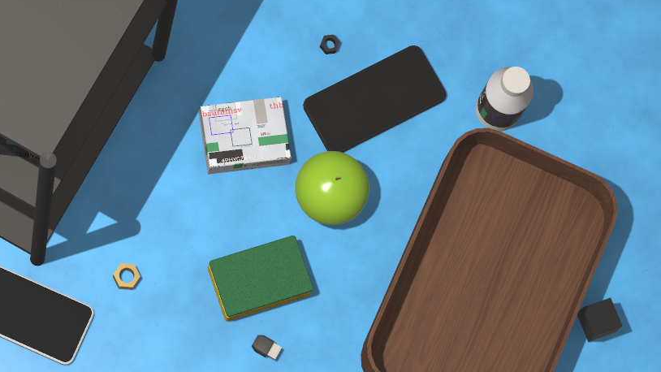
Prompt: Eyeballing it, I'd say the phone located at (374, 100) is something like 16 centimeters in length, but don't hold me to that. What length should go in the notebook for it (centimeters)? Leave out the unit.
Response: 15

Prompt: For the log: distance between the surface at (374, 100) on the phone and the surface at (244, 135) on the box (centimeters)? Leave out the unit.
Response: 16

